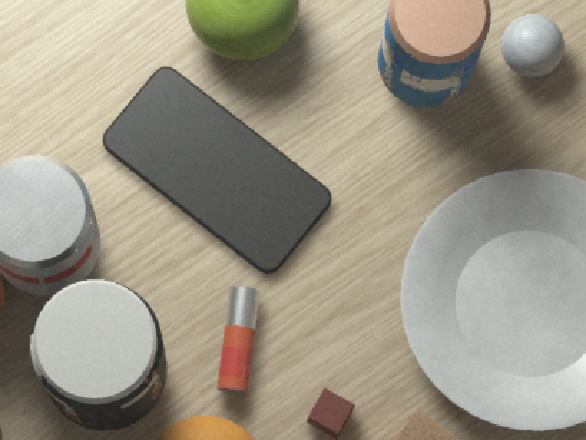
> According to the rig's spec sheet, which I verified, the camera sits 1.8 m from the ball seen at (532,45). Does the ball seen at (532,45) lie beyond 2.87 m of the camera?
no
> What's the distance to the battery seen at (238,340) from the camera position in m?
1.77 m
